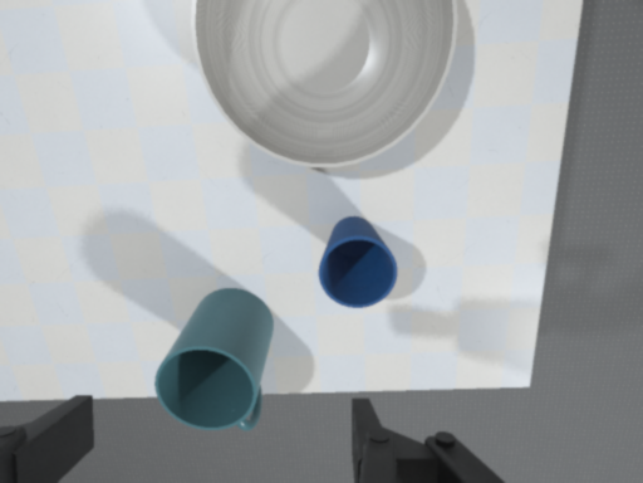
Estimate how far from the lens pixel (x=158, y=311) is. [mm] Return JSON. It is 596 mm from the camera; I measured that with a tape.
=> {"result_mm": 596}
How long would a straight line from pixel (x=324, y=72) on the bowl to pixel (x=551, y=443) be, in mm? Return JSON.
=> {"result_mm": 1805}
